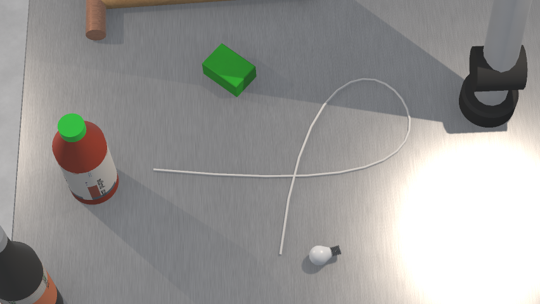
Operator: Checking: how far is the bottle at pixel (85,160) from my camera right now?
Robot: I'd estimate 1.26 metres.
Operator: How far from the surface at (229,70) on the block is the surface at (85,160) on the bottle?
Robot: Around 0.25 metres, point to point.
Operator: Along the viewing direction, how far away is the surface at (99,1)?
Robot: About 1.46 metres.
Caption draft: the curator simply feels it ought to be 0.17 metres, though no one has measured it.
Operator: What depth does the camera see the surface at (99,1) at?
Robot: I'd estimate 1.46 metres.
